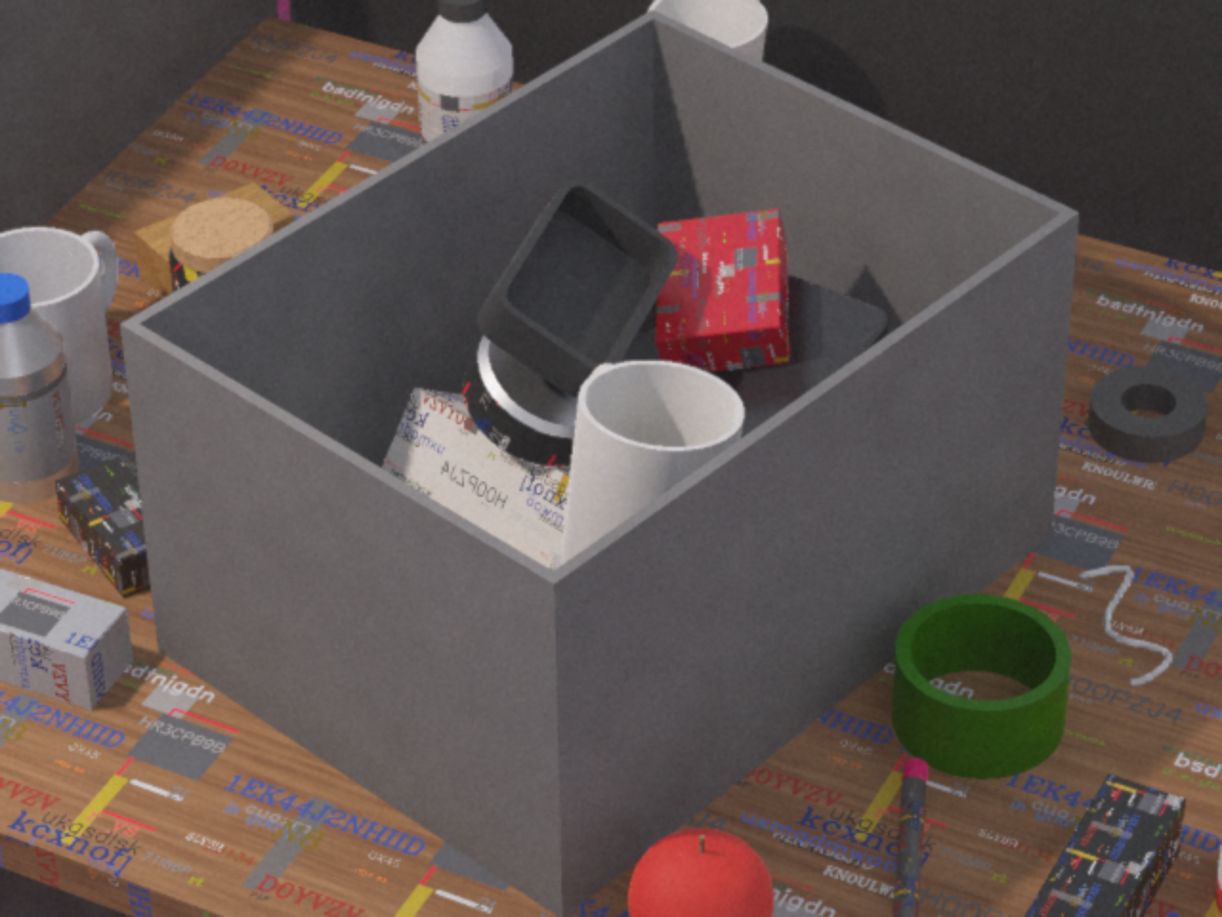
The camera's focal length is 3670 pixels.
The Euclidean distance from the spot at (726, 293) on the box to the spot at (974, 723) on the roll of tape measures 0.27 metres.
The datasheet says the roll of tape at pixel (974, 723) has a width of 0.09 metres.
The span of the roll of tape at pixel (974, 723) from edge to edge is 0.09 metres.
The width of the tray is 0.08 metres.
